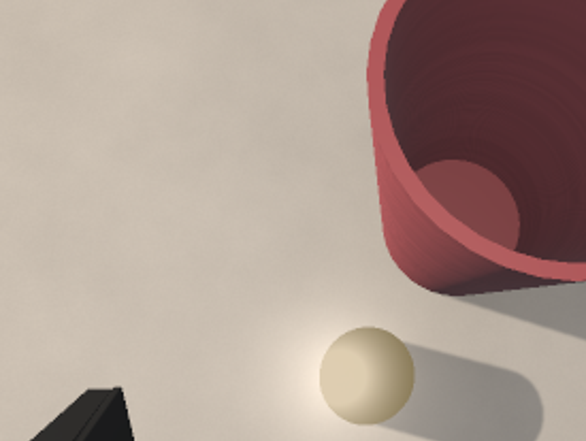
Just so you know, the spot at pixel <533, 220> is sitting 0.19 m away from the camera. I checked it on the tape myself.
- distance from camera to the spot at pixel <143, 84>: 0.23 m
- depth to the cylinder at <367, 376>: 0.18 m
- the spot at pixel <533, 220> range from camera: 0.19 m
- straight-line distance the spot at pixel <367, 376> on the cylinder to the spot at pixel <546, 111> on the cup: 0.09 m
